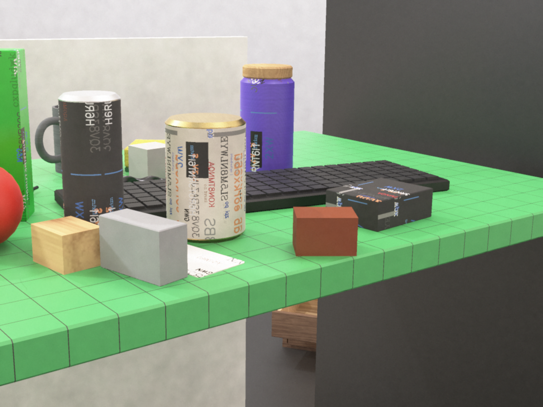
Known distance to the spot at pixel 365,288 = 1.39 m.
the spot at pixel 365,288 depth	1.39 m
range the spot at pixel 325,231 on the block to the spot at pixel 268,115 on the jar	0.32 m
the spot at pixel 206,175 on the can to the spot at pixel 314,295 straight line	0.14 m
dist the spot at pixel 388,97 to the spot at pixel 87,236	0.76 m
